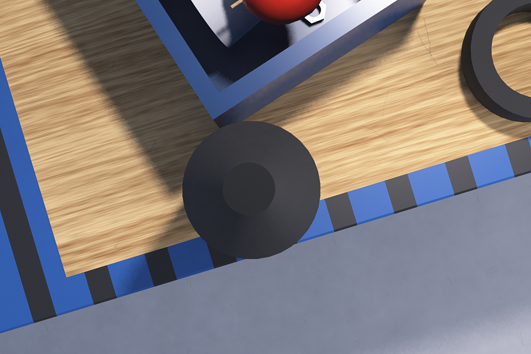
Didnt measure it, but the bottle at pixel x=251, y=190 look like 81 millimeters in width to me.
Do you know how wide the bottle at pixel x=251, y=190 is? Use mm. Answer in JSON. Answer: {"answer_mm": 87}
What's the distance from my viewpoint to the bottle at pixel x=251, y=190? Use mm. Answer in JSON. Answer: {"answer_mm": 664}
